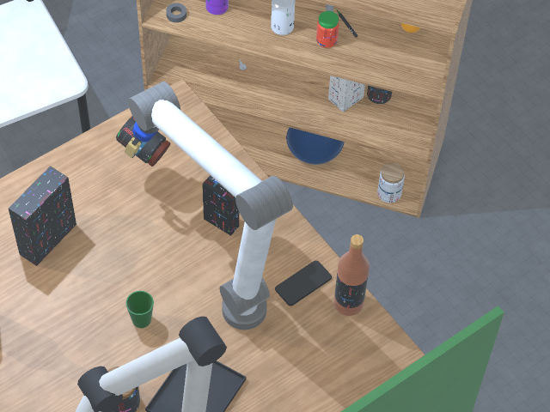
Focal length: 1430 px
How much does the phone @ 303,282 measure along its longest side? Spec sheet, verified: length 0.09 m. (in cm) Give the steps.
Real size ≈ 9.0 cm (your figure)
No estimate is needed, so the answer is 9.0 cm.
